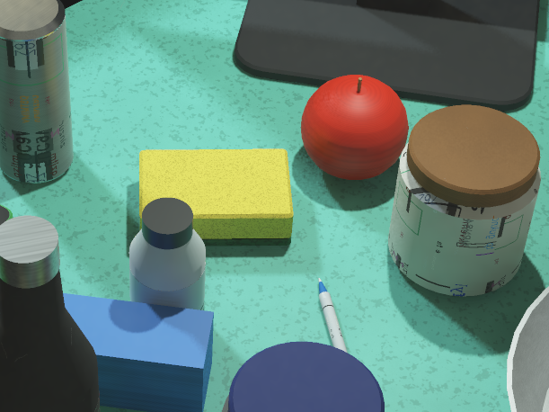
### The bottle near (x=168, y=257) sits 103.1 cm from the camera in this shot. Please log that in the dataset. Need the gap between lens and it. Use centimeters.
103.1 cm from the camera.

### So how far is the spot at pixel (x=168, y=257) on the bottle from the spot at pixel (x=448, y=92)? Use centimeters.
36.3 cm

